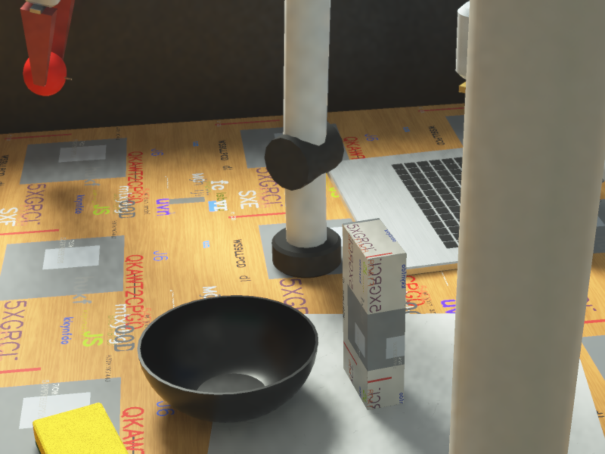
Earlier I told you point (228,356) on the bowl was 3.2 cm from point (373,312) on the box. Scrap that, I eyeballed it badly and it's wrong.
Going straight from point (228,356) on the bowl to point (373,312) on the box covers 20.4 cm.
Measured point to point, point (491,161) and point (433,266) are 82.7 cm apart.
